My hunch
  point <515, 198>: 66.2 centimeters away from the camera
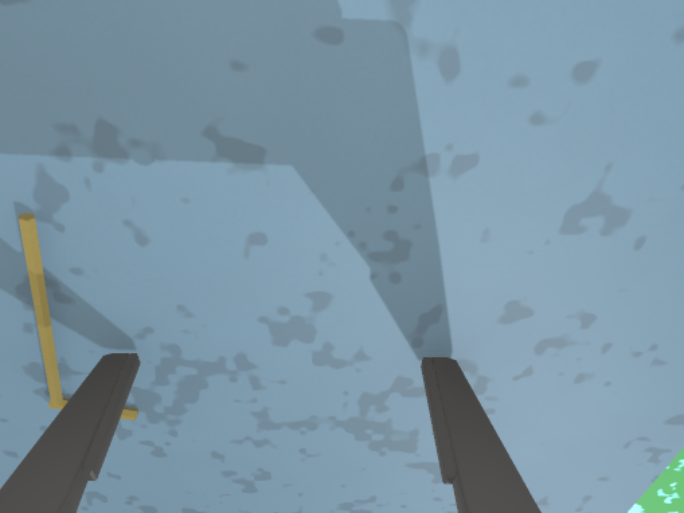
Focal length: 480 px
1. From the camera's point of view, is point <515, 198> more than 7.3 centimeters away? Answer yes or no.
Yes
